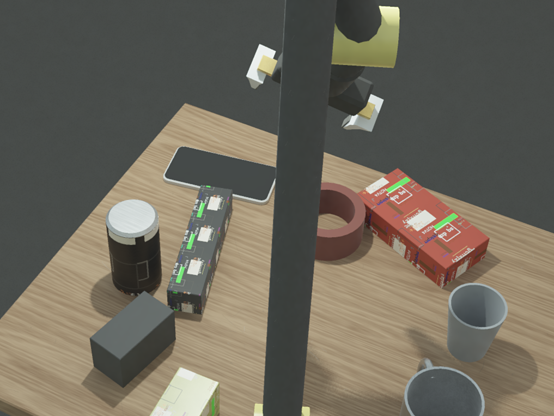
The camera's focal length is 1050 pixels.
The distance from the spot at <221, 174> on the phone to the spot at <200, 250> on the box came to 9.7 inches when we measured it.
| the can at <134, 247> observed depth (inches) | 70.1 |
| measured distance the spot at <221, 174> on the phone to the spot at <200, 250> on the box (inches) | 9.7 |
